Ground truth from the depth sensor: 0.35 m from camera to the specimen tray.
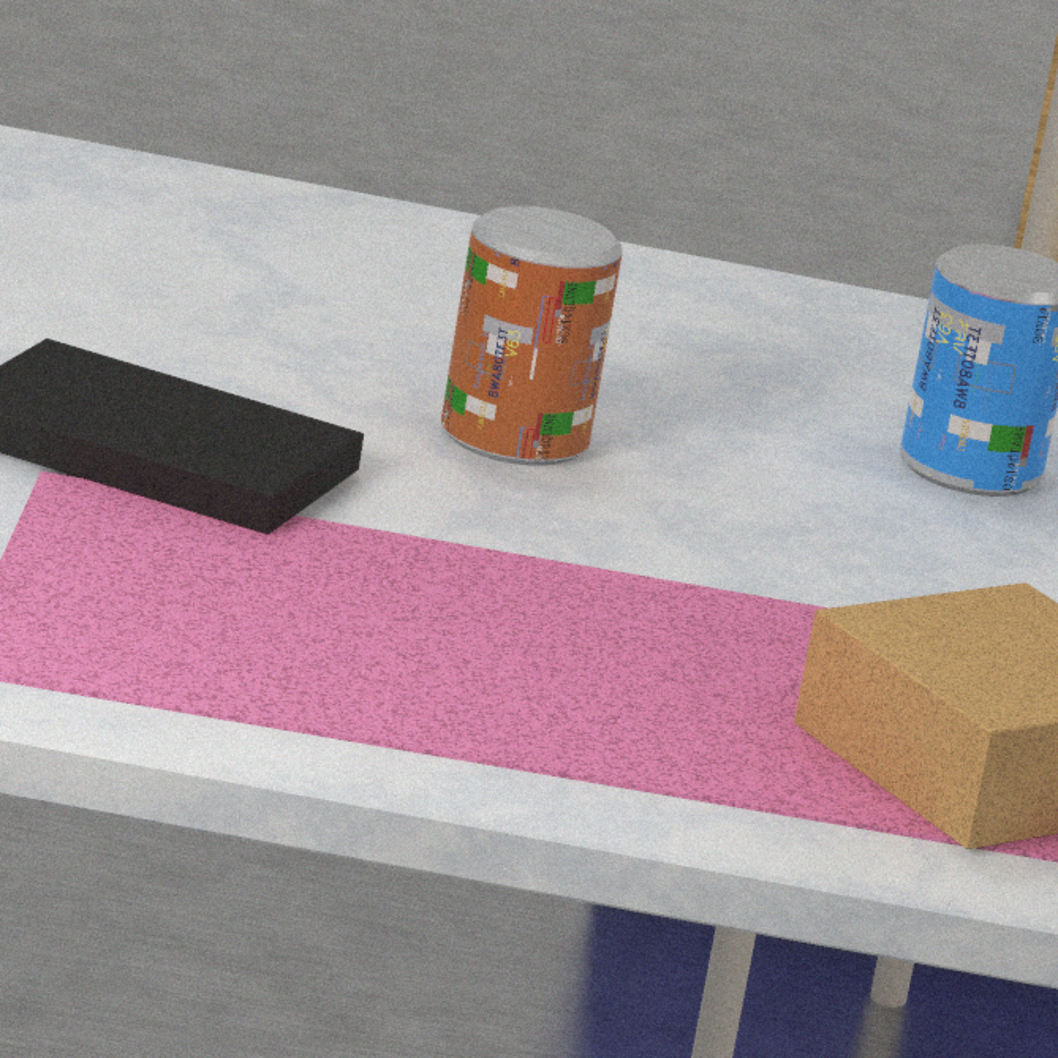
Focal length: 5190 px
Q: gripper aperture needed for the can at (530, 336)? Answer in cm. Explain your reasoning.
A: Distance from the camera ≈ 251.6 cm
Edges: (455, 323), (605, 348)
Span in pixels = √((605 - 455)² + (348 - 323)²) = 152 px
True span = distance from the camera · span in pixels / focal length = 251.6 · 152 / 5190 = 7.4 cm
